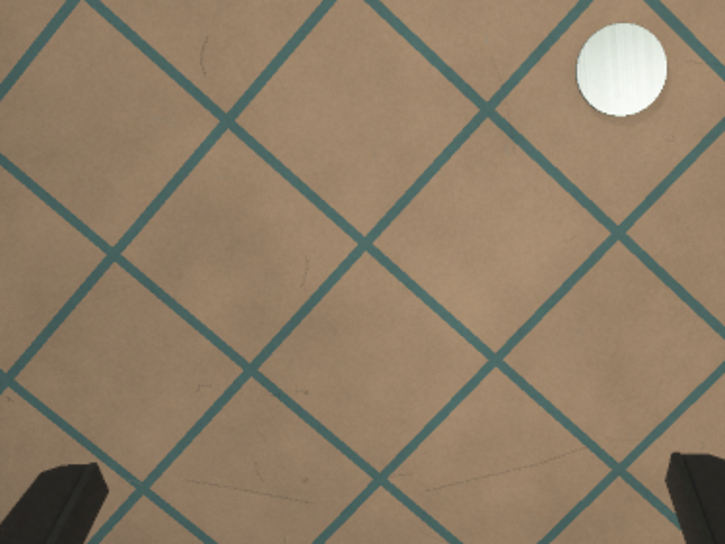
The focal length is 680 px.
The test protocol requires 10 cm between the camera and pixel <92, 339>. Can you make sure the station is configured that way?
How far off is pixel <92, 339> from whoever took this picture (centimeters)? 20.6 cm
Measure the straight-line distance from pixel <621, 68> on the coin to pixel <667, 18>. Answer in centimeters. 1.8 cm
